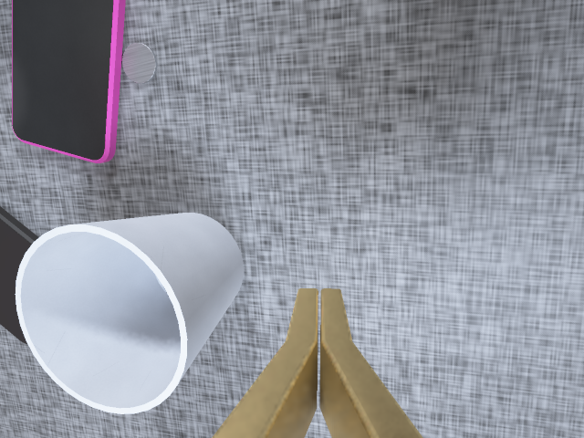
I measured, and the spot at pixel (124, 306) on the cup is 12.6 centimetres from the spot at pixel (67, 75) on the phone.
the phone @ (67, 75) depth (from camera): 25.2 centimetres.
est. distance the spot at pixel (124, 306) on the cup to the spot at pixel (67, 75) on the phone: 12.6 centimetres.
